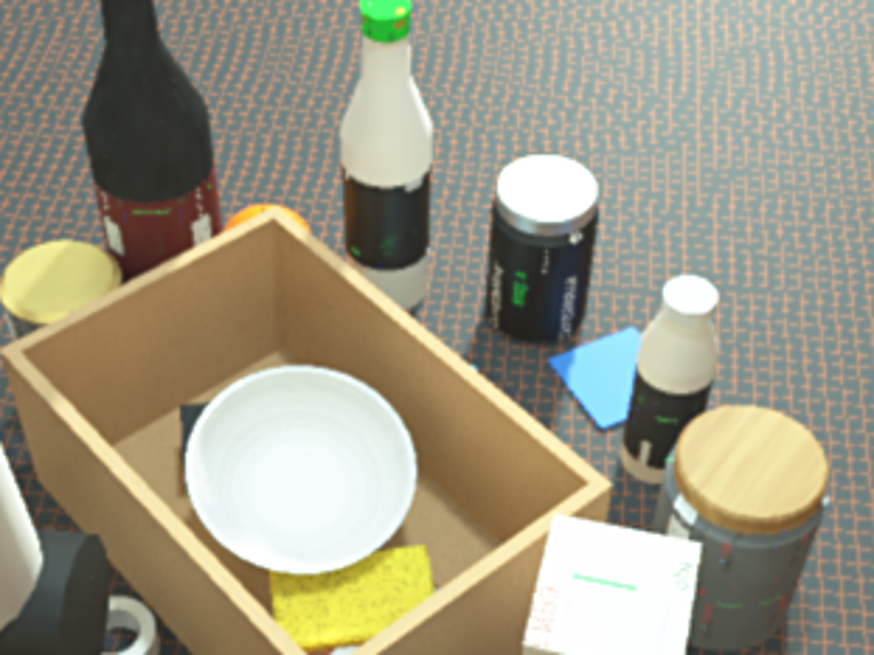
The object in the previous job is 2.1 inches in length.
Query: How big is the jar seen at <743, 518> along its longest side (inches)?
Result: It's 5.6 inches long.
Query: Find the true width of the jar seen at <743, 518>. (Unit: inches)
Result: I'd estimate 3.3 inches.
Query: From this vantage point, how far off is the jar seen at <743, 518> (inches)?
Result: Its depth is about 30.2 inches.
